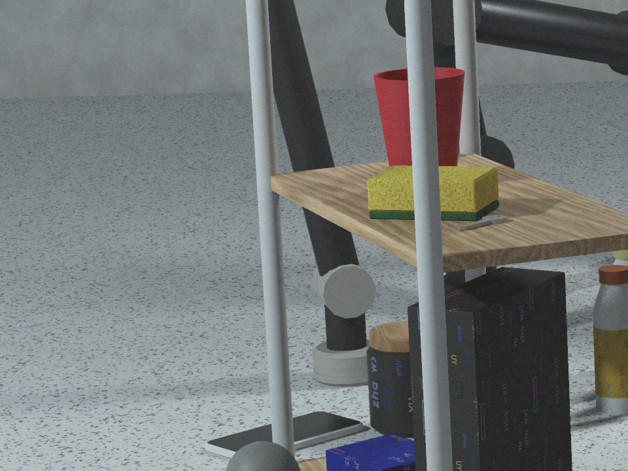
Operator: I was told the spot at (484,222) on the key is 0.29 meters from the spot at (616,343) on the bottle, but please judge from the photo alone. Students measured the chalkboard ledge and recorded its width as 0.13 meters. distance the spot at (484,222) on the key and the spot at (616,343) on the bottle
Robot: 0.5 meters
